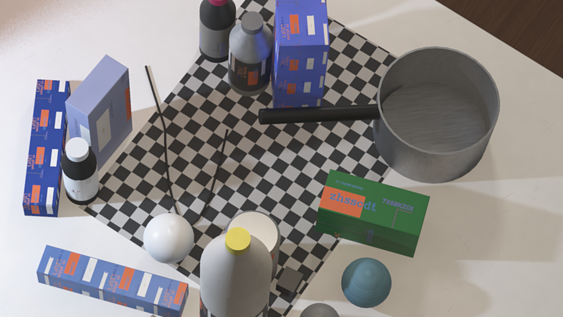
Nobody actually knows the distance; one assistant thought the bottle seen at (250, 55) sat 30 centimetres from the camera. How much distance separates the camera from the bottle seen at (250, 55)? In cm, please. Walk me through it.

Real size: about 6.0 cm
Endpoints: (228, 52), (271, 55)
Size in pixels = sqrt((271 - 228)^2 + (55 - 52)^2) = 43 px
Focal length: about 1710 px
Distance = focal length * real size / size in pixels = 1710 * 6.0 / 43 = 238.6 cm
